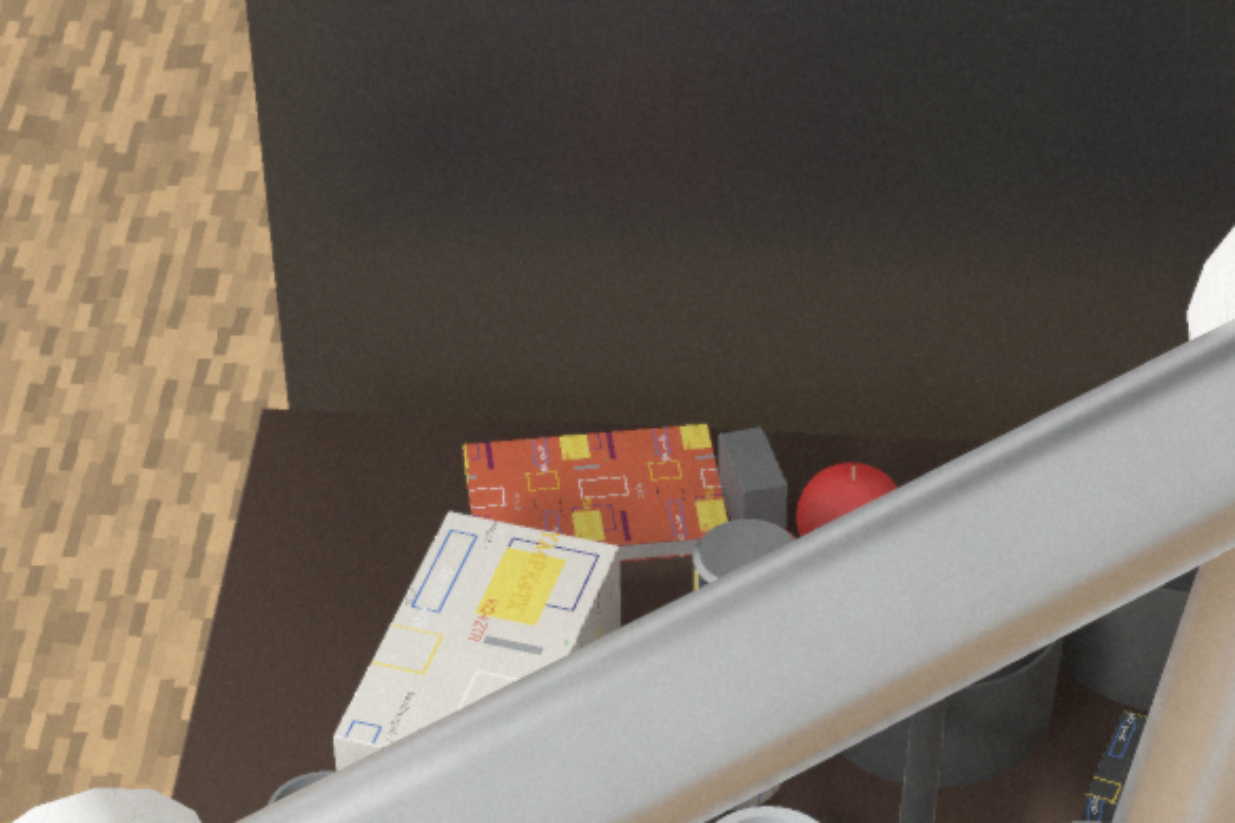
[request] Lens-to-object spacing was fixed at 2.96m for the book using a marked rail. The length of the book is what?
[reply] 0.22m.
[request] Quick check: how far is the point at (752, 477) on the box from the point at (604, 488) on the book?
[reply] 0.14m.
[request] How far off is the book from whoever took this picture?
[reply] 2.96m.
